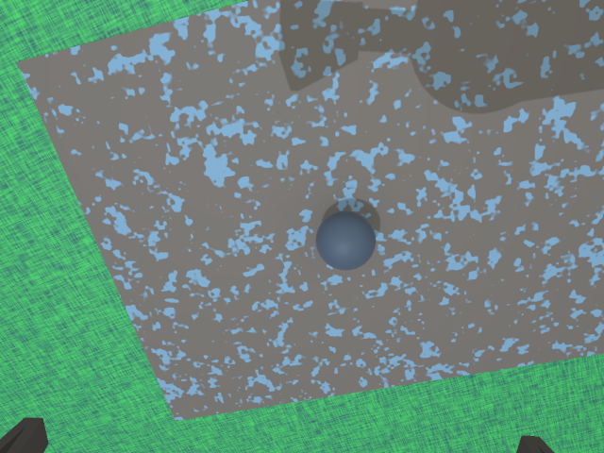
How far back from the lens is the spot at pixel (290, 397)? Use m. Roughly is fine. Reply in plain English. Roughly 0.4 meters.
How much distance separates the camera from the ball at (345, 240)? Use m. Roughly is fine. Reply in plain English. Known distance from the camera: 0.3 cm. About 0.3 meters, going by the photo. Is 0.3 cm a typo?
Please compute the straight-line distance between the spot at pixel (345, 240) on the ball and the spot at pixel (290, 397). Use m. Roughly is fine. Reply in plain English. Around 0.17 meters, point to point.
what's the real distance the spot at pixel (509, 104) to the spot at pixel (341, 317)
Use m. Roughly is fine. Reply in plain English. About 0.19 meters apart.
